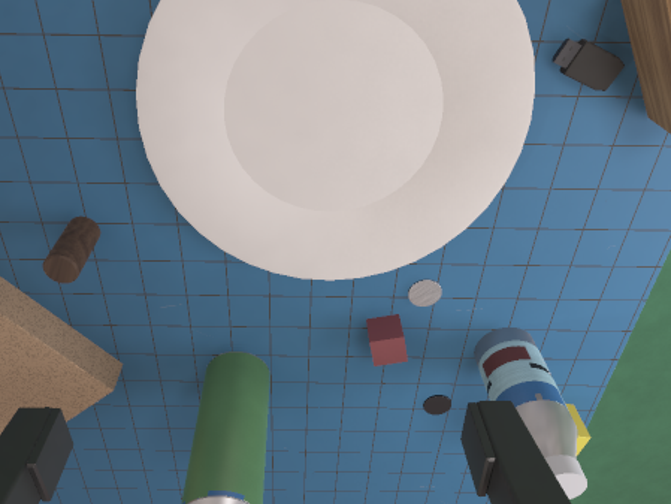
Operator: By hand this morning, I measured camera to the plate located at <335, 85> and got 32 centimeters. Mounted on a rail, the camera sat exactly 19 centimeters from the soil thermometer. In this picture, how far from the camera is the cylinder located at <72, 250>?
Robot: approx. 33.2 centimeters
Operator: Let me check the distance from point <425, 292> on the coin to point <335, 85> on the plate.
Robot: approx. 16.7 centimeters
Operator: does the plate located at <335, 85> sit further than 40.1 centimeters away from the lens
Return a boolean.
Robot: false
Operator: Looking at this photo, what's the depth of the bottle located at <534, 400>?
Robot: approx. 38 centimeters
